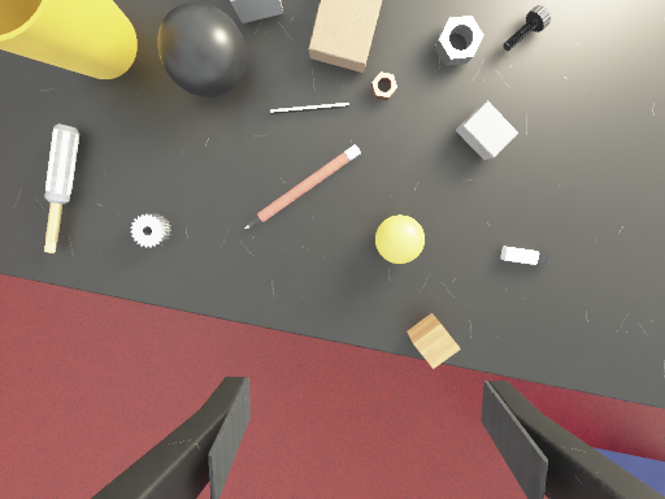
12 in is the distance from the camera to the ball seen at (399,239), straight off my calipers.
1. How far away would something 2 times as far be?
24 in
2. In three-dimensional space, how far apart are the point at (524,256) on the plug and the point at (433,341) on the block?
4.5 in
